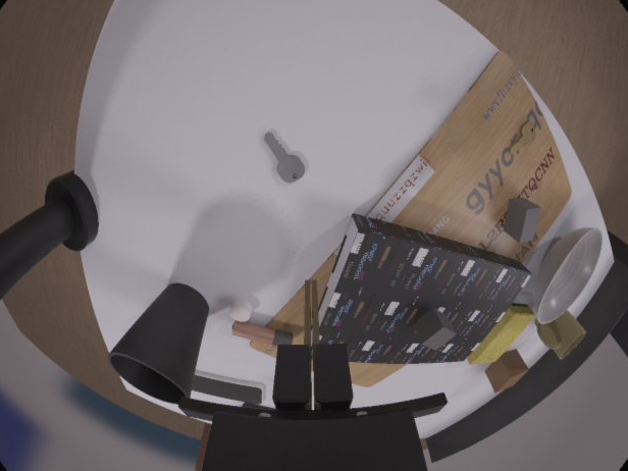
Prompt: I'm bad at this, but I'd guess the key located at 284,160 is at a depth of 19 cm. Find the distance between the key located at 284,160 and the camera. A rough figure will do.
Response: 17 cm

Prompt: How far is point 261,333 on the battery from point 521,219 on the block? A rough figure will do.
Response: 29 cm

